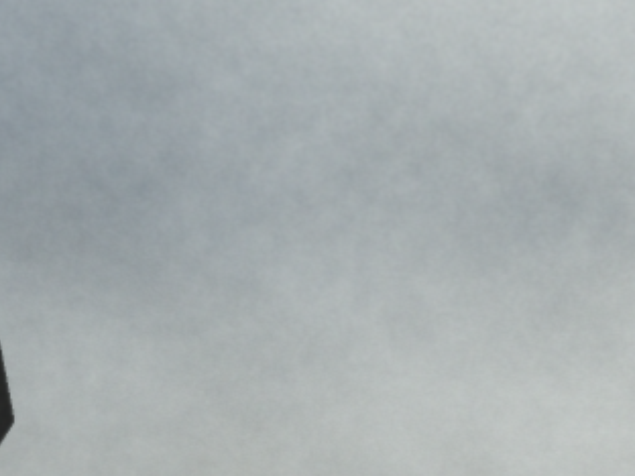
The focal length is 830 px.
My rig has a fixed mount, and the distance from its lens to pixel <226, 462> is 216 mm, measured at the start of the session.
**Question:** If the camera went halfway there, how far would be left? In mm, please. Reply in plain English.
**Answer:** Going by the figure you gave, it's 108 mm.

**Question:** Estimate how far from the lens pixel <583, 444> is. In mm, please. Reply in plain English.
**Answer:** Pixel <583, 444> has a depth from the camera of 190 mm.

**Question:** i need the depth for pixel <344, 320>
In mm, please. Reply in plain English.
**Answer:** In camera coordinates, pixel <344, 320> has a depth of 171 mm.

